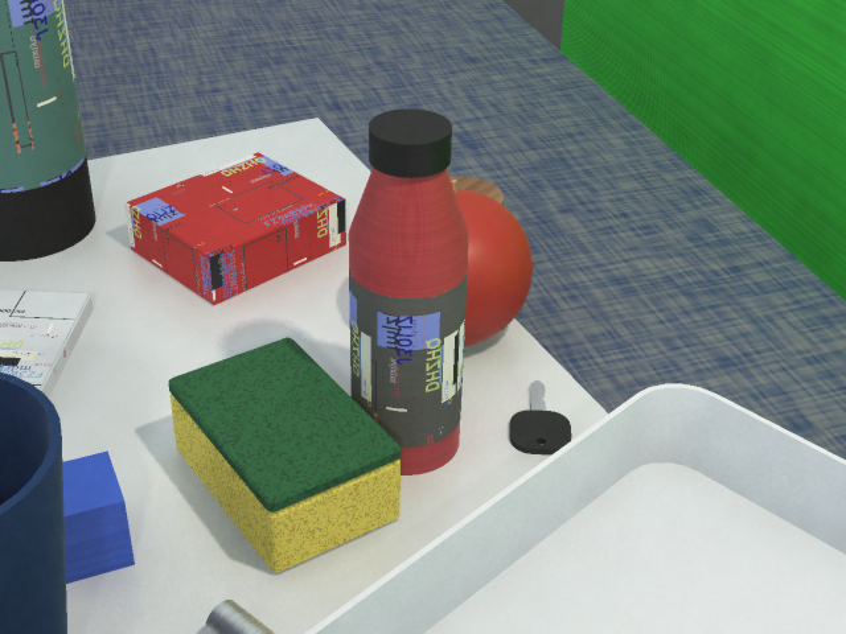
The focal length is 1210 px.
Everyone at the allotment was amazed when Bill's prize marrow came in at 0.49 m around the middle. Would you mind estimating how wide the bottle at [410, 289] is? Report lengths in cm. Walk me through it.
Depth ≈ 46.2 cm
Endpoints: (349, 291), (465, 291)
Size in the image = 465 - 349 = 116 px
Actual size = depth * size in the image / focal length = 46.2 * 116 / 1210 = 4.4 cm
